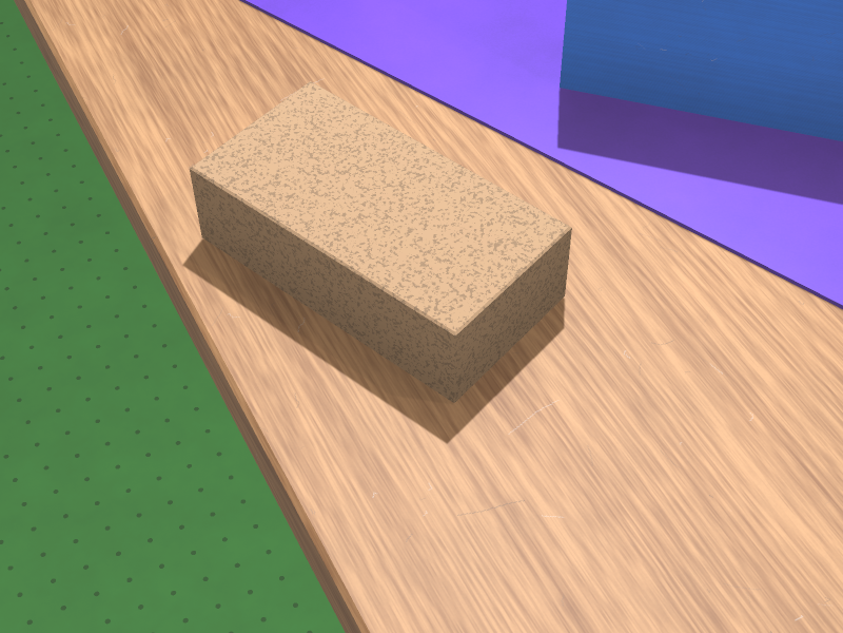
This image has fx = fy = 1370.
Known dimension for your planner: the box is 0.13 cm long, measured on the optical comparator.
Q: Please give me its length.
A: It looks closer to 0.13 m, so I'd double-check that 0.13 cm.
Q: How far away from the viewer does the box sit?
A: approximately 0.471 m
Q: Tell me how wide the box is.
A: approximately 0.073 m
